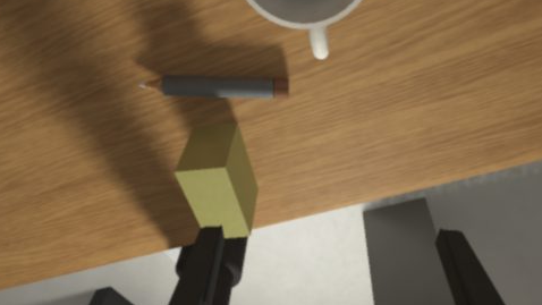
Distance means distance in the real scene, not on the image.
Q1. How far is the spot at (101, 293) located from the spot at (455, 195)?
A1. approx 2.051 m

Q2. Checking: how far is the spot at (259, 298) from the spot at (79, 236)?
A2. Approximately 1.975 m.

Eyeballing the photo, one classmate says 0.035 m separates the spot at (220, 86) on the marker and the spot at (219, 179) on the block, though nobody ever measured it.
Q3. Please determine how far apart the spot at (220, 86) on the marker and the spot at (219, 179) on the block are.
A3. Close to 0.082 m.

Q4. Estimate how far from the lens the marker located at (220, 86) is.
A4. I'd estimate 0.332 m.

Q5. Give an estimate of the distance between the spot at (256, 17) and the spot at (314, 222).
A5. Estimated: 1.611 m.

